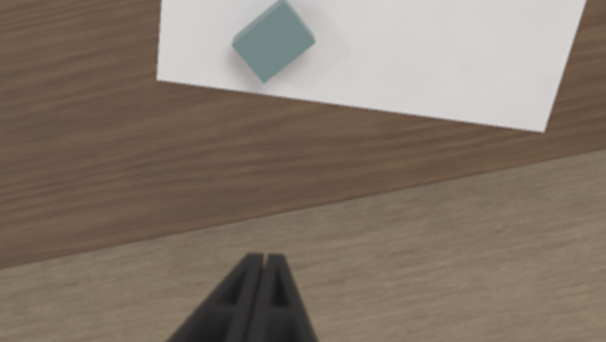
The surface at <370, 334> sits 1502 mm from the camera.
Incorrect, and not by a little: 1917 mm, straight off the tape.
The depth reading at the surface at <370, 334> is 1917 mm.
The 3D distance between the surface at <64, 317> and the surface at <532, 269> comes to 1419 mm.
